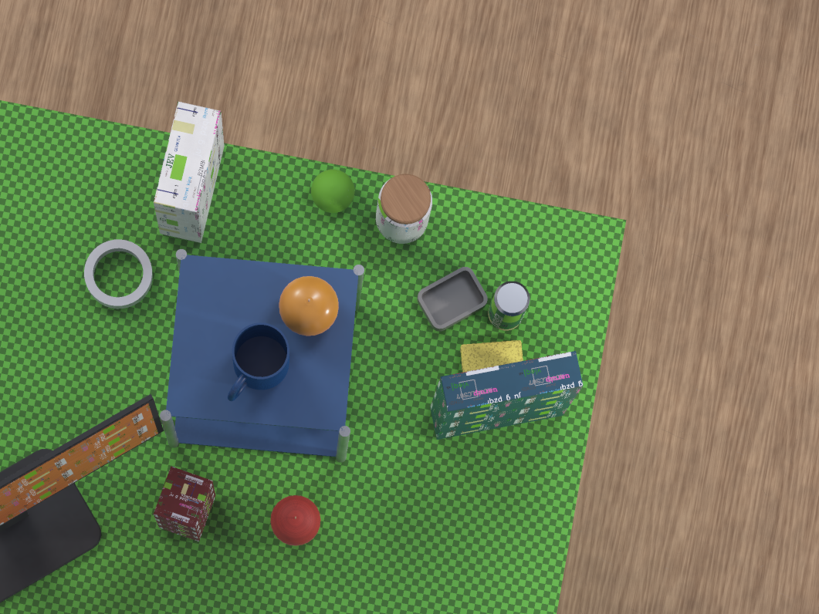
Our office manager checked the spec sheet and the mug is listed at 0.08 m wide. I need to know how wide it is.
The answer is 0.08 m.
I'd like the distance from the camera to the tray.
It's 4.48 m away.
